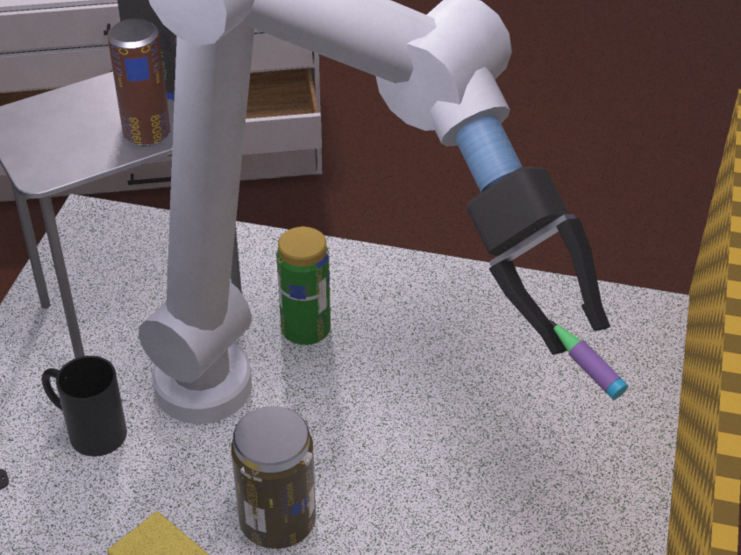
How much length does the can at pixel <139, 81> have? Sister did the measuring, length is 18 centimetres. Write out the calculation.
Physical span ≈ 18.0 cm, as given
There's nothing to calculate: the length is 18.0 cm.
